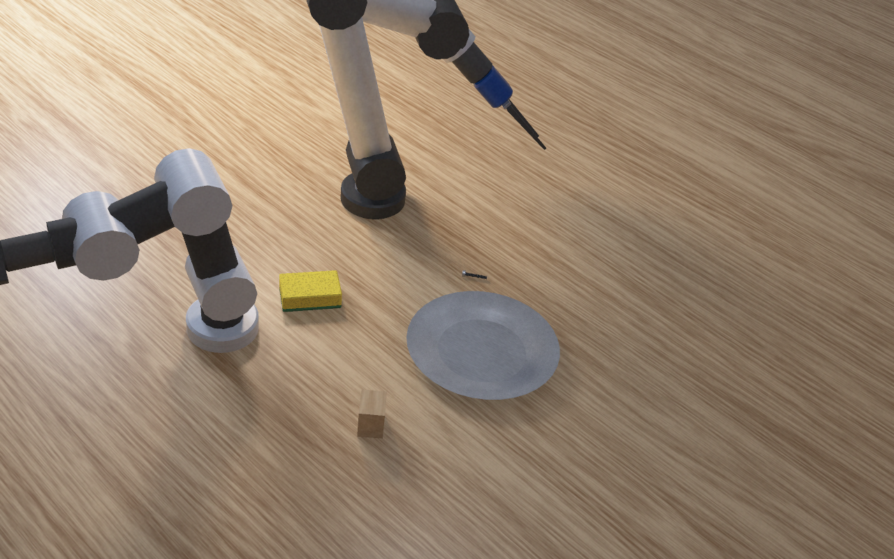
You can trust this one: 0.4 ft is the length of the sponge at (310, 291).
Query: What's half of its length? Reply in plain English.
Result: It works out to 0.2 ft.
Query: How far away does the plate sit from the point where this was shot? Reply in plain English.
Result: The depth of the plate is 7.1 ft.
